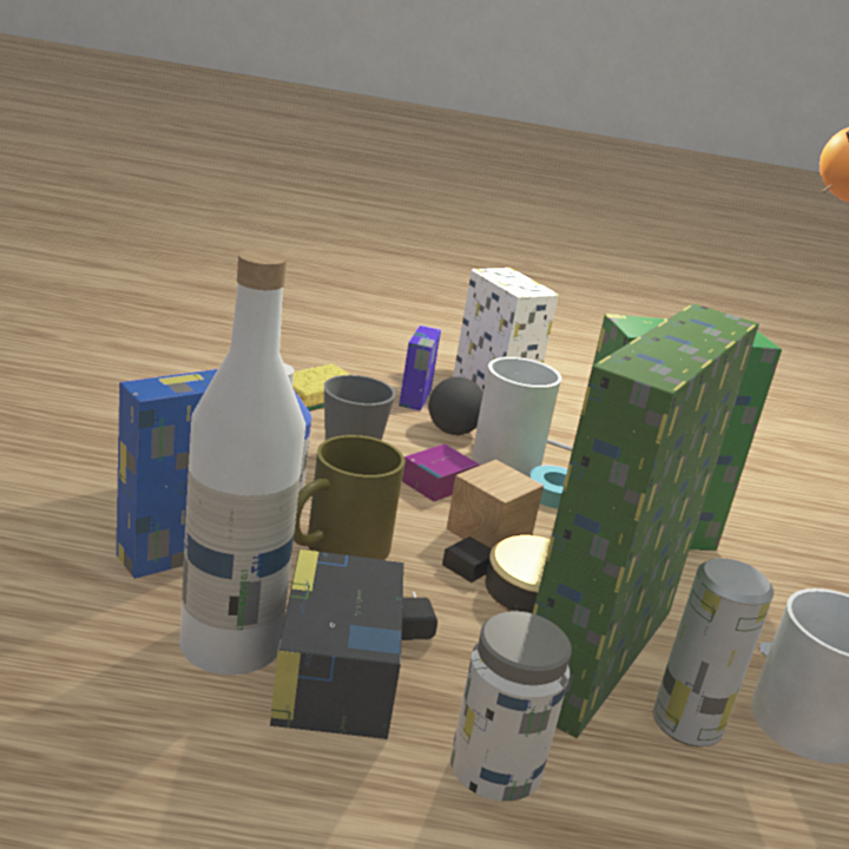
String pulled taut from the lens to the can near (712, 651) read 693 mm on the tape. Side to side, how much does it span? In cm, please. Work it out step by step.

Depth = 69.3 cm (as stated)
Edges: (674, 640), (748, 665)
Size in the image = √((748 - 674)² + (665 - 640)²) = 78 px
Focal length ≈ 990 px
Real size = depth × size in the image / focal length = 69.3 × 78 / 990 = 5.5 cm
